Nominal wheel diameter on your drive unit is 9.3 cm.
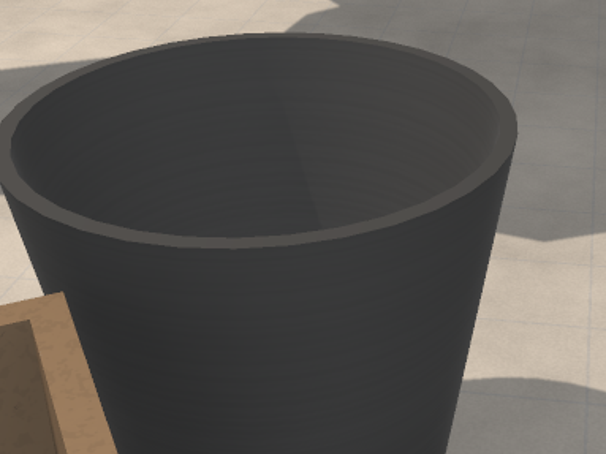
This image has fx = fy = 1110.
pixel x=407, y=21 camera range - 48.8 cm
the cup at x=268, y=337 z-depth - 16.6 cm
